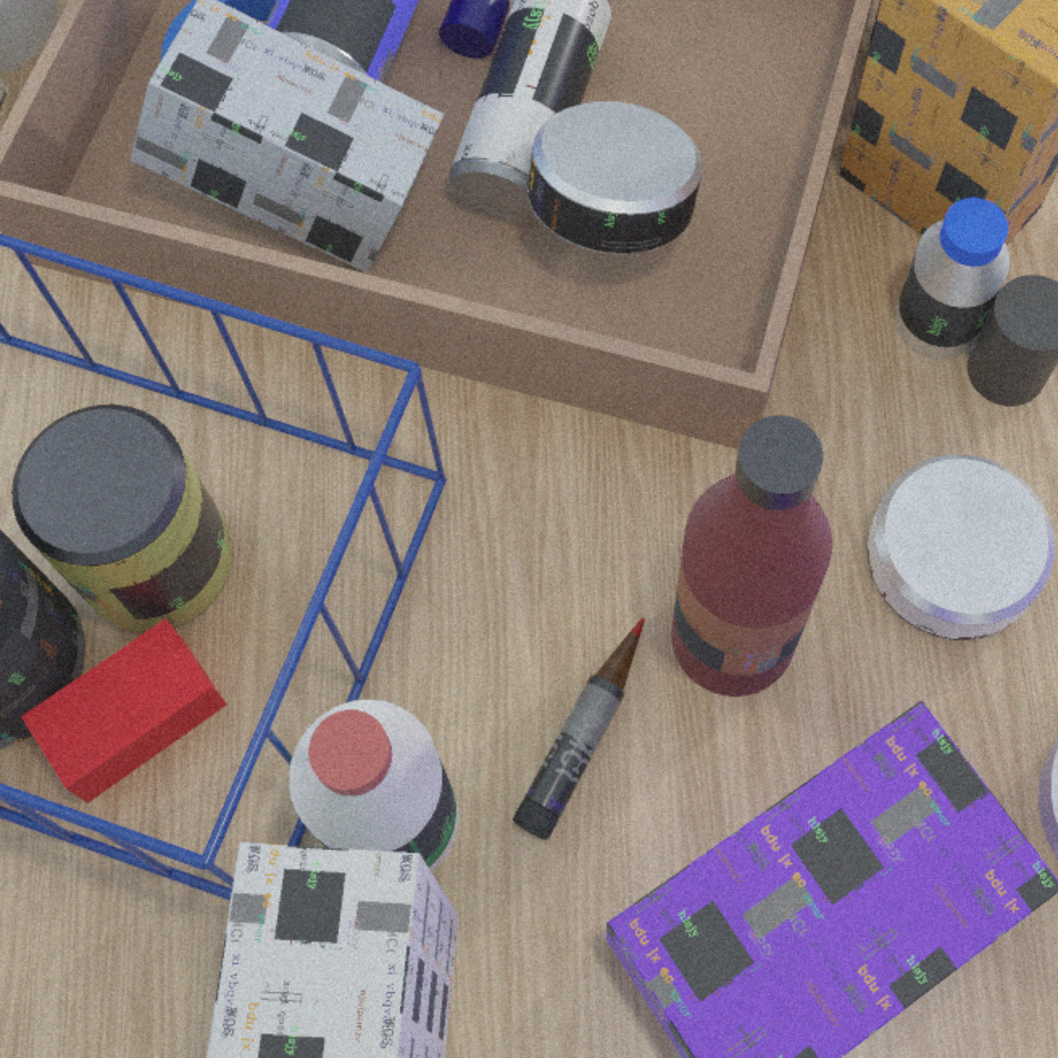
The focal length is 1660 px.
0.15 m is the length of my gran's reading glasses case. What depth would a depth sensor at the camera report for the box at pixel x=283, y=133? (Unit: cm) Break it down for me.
True size ≈ 13.1 cm
Edges: (155, 71), (406, 196)
Size in pixels = sqrt((406 - 155)^2 + (196 - 71)^2) = 280 px
Depth = focal length * true size / size in pixels = 1660 * 13.1 / 280 = 77.7 cm
